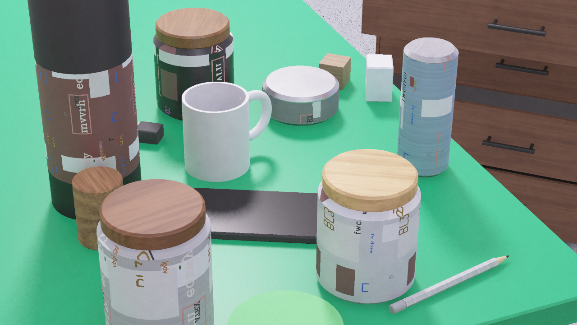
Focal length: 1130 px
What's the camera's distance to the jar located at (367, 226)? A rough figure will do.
36 inches
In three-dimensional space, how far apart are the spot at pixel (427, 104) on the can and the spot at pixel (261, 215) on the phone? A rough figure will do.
8 inches
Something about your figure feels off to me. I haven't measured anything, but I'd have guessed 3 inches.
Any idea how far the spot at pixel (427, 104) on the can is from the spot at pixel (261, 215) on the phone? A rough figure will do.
8 inches
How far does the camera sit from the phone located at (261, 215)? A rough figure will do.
42 inches
